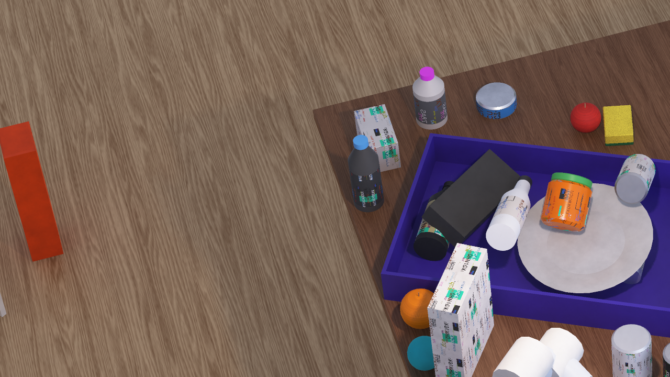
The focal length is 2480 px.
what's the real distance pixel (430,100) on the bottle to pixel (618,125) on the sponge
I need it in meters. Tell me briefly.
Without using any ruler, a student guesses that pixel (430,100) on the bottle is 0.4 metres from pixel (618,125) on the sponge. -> Straight-line distance, pixel (430,100) on the bottle to pixel (618,125) on the sponge: 0.39 metres.
